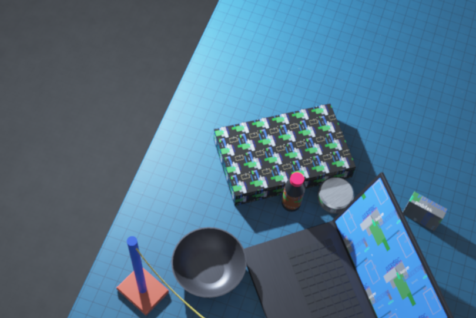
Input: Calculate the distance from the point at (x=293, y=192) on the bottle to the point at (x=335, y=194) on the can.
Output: 0.13 metres.
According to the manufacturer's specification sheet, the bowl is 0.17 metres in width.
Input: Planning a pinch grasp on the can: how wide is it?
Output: 0.09 metres.
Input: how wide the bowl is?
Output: 0.17 metres.
